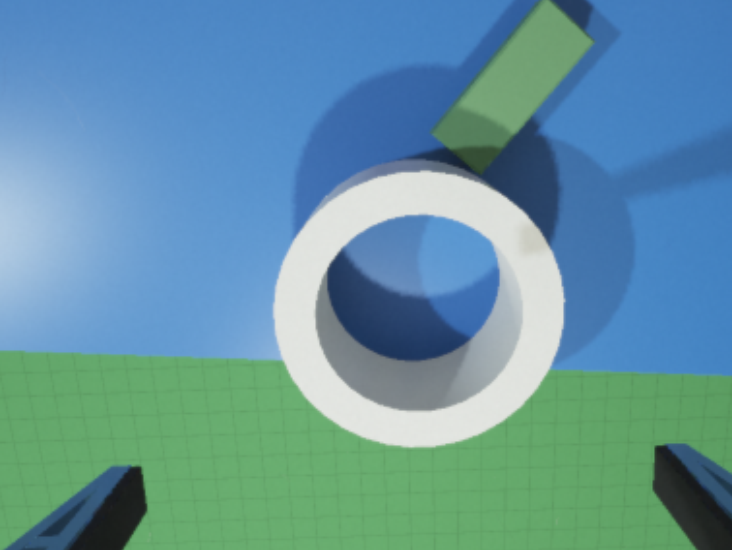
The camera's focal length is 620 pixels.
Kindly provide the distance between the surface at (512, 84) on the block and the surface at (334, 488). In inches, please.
Between the surface at (512, 84) on the block and the surface at (334, 488), the distance is 8 inches.

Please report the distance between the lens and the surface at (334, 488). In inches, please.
Relative to the camera, the surface at (334, 488) sits at a depth of 11.9 inches.

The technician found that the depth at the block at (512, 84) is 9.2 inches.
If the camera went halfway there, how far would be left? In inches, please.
That would be 4.6 inches.

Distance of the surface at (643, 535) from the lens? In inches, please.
The scene depth at the surface at (643, 535) is 12.2 inches.

